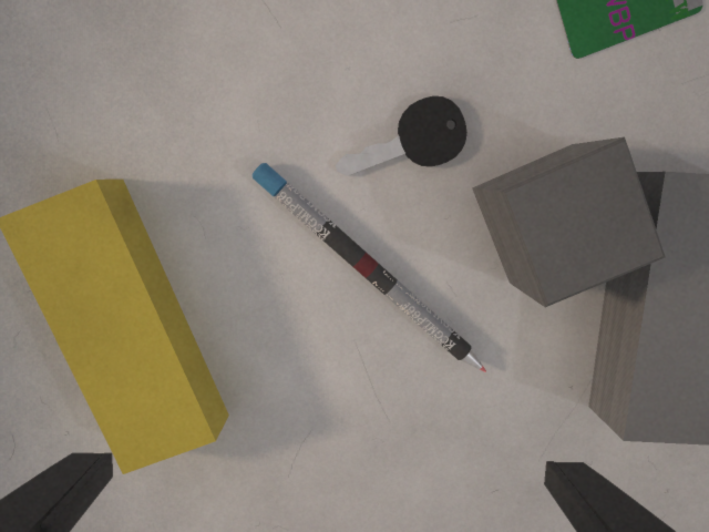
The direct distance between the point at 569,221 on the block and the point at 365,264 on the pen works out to 80 millimeters.
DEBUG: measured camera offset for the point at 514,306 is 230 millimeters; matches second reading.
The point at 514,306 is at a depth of 230 millimeters.
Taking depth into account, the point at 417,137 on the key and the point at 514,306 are 86 millimeters apart.
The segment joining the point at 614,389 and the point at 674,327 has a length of 36 millimeters.
